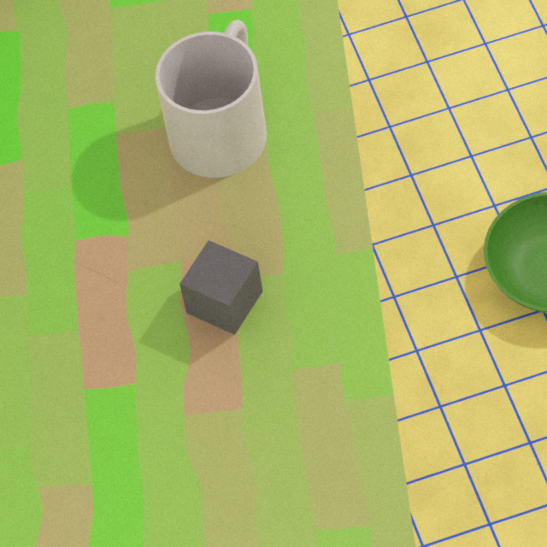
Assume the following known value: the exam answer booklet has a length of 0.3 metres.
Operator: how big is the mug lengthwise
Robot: 0.12 metres.
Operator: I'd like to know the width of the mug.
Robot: 0.08 metres.
